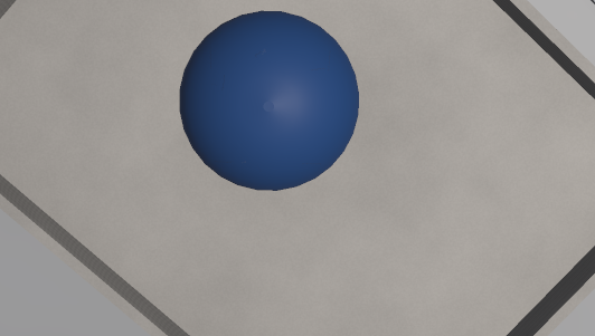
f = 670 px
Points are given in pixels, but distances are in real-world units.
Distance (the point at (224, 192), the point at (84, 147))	5.3 centimetres
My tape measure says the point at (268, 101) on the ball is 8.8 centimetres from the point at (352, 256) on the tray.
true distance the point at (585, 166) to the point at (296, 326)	12.2 centimetres
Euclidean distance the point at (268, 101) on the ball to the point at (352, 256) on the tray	8.8 centimetres
